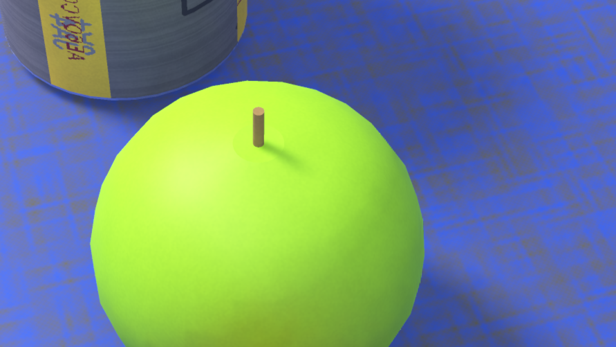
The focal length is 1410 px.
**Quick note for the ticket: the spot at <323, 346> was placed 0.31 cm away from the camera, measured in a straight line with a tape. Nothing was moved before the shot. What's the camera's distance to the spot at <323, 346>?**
That 0.31 cm doesn't fit this picture. I'd estimate 0.306 metres.

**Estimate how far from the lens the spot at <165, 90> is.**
0.41 metres

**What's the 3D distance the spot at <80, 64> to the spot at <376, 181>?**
0.122 metres

